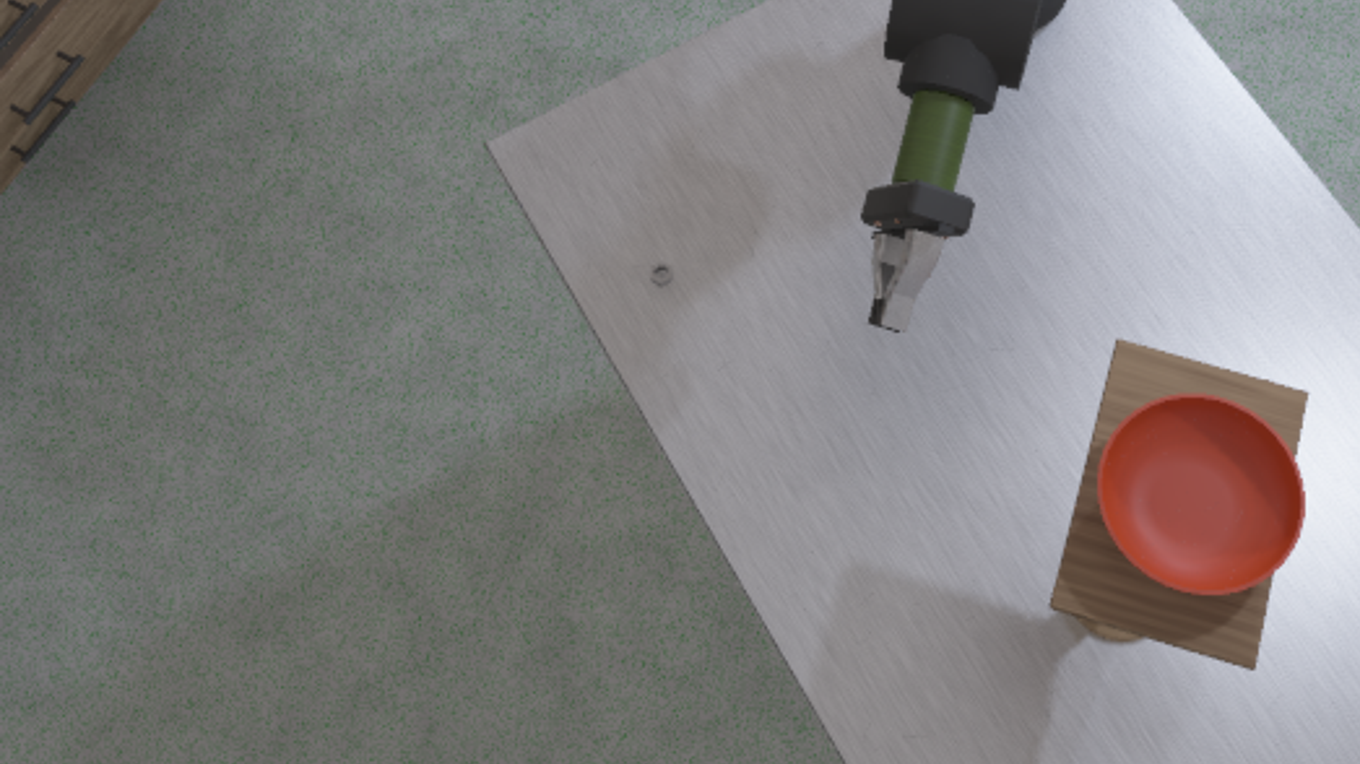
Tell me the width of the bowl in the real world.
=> I'd estimate 13.8 cm.
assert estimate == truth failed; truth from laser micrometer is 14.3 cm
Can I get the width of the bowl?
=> 14.3 cm
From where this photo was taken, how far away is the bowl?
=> It's 113.8 cm away.
